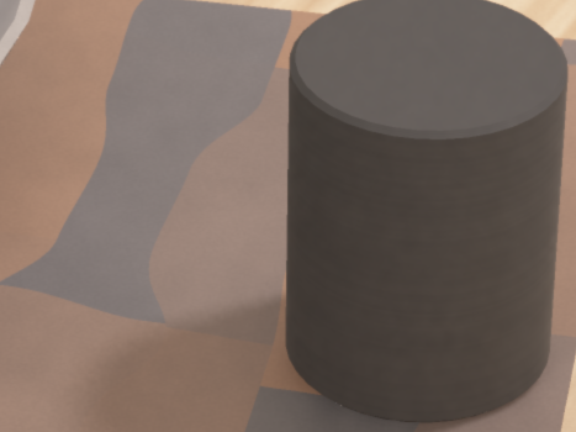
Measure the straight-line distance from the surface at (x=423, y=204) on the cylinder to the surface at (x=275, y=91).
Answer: 13.6 cm
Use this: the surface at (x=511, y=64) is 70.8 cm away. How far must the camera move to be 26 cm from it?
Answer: 44.8 cm
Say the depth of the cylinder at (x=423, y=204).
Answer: 69.5 cm
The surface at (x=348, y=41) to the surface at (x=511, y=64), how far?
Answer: 3.4 cm
